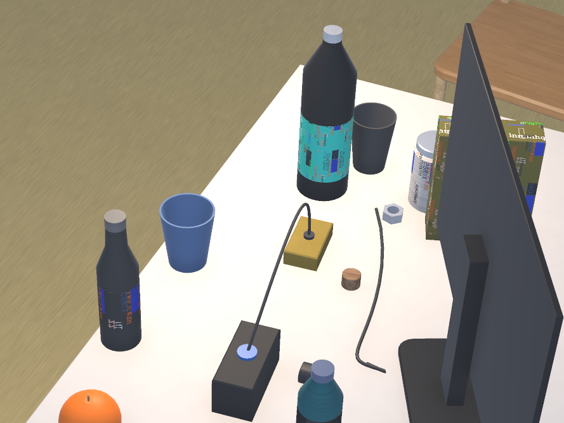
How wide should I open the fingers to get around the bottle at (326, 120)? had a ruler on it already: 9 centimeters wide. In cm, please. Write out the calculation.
Actual size: about 9.0 cm (your figure)
Answer: 9.0 cm
